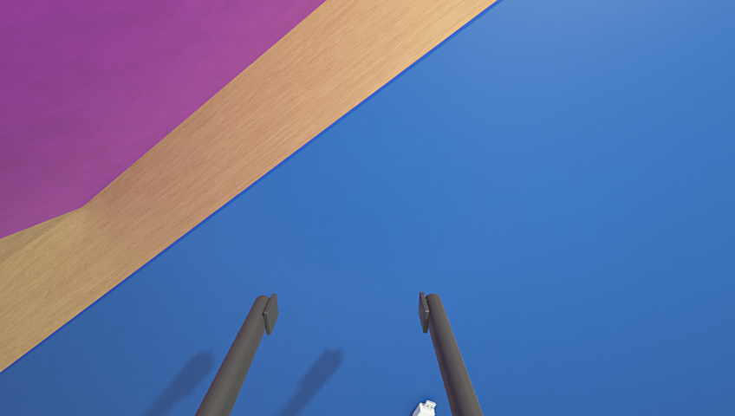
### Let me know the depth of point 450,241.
about 0.211 metres

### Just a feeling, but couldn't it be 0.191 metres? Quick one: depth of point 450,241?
about 0.211 metres

